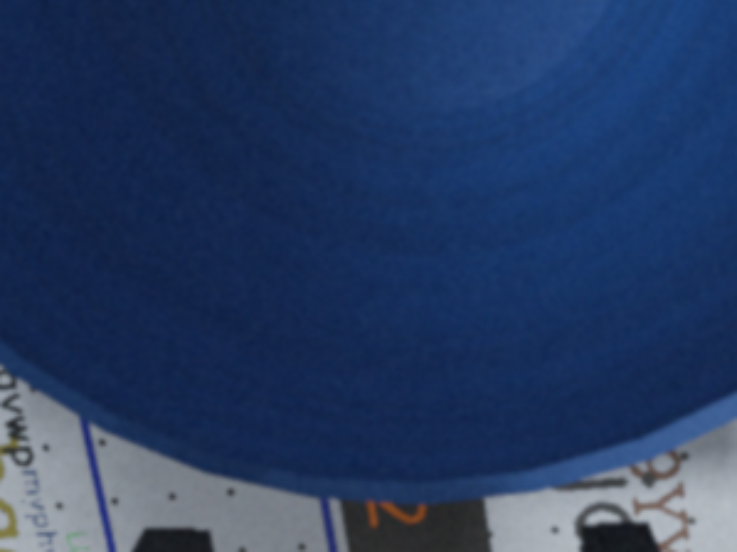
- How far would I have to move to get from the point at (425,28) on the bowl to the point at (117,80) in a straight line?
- Around 0.055 m.
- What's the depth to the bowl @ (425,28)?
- 0.158 m, roughly.
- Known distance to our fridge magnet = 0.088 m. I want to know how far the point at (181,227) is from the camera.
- The camera is 0.155 m from the point at (181,227).
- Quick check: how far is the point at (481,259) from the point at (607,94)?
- I'd say 0.036 m.
